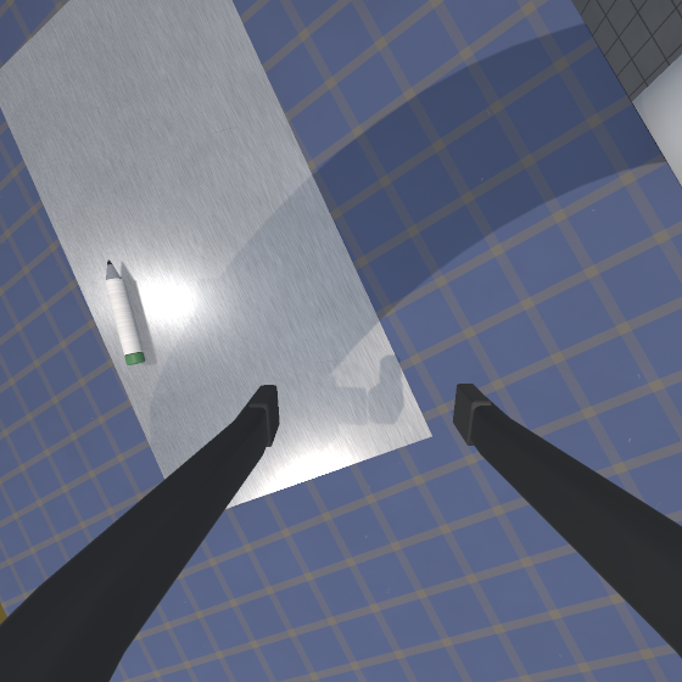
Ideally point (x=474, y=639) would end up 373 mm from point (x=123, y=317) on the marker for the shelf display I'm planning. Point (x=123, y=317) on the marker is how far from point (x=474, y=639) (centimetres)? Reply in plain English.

Estimated: 35.5 cm.

